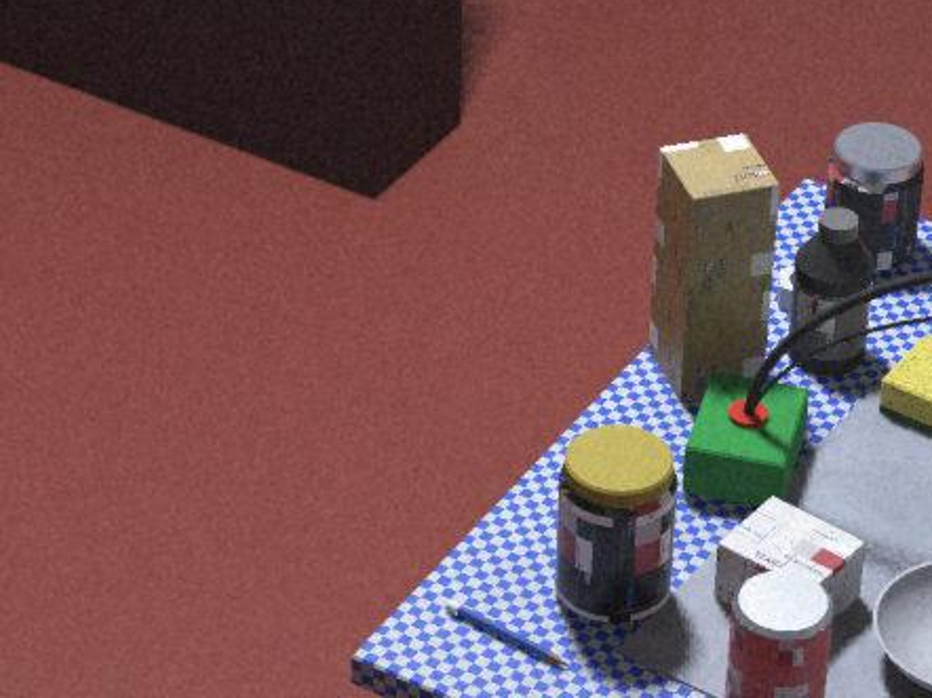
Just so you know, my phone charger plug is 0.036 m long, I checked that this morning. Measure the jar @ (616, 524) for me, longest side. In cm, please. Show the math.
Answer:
Depth ≈ 233.6 cm
Edge pixels: (610, 620), (621, 425)
Apparent size = √((621 - 610)² + (620 - 425)²) = 195 px
Focal length ≈ 3380 px
Real size = depth · apparent size / focal length = 233.6 · 195 / 3380 = 13.5 cm
